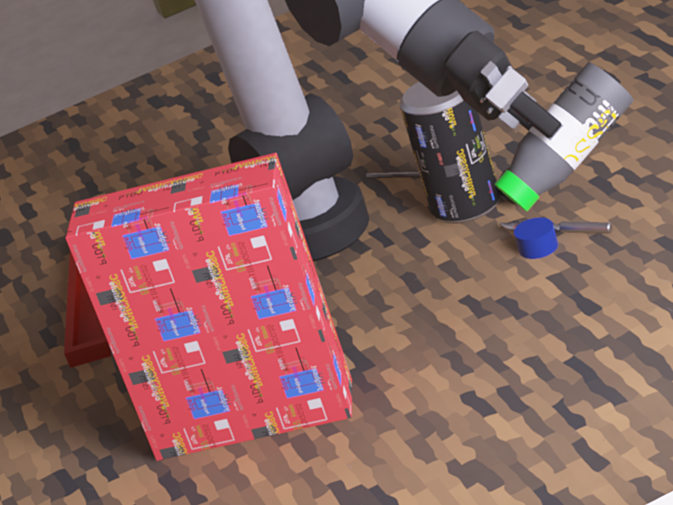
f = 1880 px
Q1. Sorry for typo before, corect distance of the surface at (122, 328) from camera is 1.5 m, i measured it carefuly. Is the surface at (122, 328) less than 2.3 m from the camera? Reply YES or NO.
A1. YES

